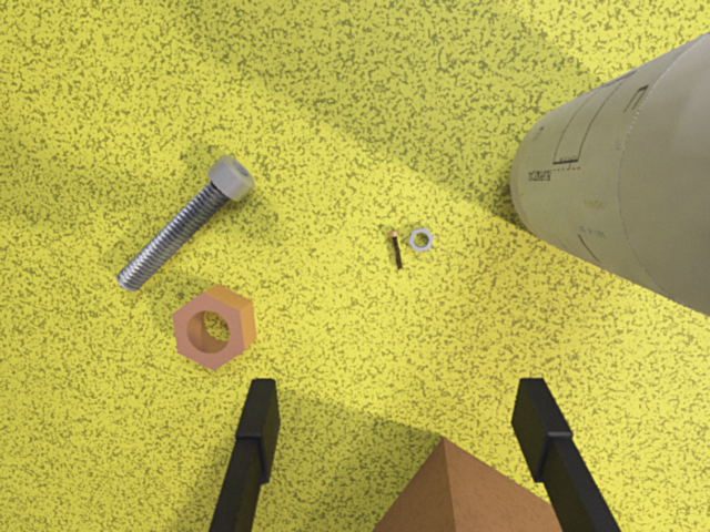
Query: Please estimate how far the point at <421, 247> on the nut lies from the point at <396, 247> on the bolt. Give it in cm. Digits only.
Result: 1.1
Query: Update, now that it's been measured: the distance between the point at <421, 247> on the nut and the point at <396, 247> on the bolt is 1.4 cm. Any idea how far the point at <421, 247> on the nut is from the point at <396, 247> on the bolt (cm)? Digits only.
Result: 1.4
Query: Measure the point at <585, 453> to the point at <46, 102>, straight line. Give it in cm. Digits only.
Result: 39.3
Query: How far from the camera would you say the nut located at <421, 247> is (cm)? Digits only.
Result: 25.9
